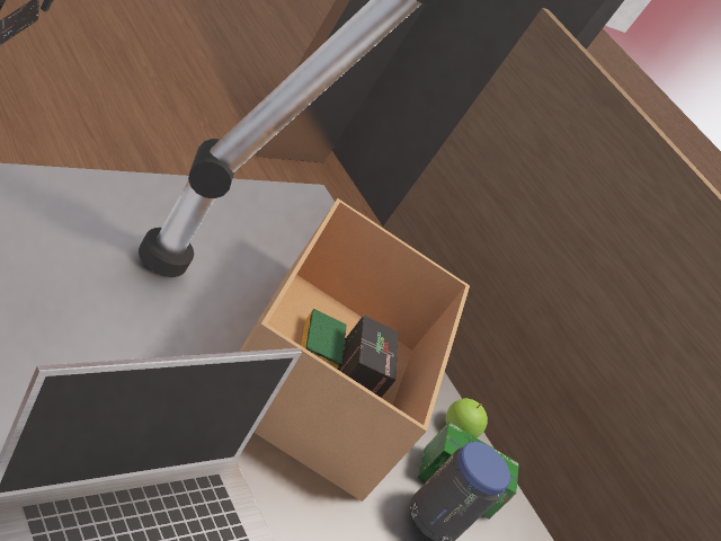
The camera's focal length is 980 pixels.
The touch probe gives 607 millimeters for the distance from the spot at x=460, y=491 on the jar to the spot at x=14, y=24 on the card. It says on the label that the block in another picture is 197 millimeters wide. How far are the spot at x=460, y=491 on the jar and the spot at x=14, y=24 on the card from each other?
607 millimeters.
